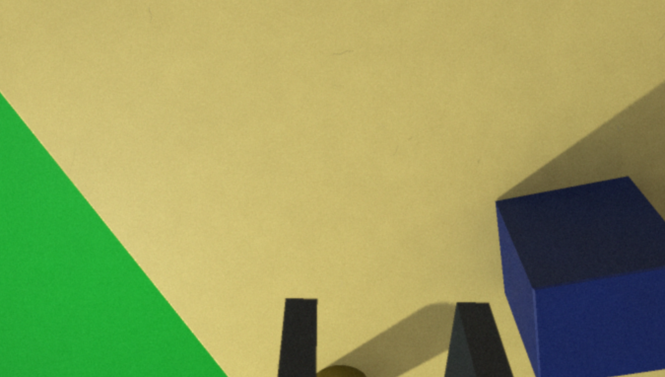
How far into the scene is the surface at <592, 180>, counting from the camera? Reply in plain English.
That's 0.28 m.
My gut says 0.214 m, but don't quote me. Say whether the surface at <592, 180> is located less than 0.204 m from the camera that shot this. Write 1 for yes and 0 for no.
0
